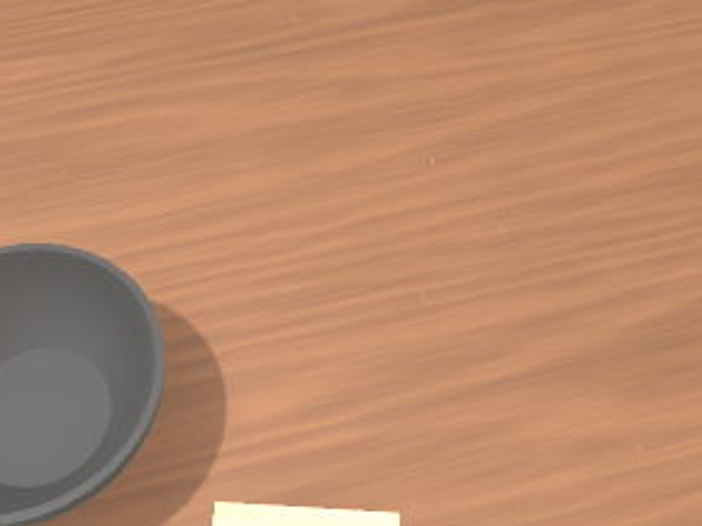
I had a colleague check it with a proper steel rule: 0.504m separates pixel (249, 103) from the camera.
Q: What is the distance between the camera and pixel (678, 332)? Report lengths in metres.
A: 0.438
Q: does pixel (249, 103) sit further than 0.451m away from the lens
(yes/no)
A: Yes.
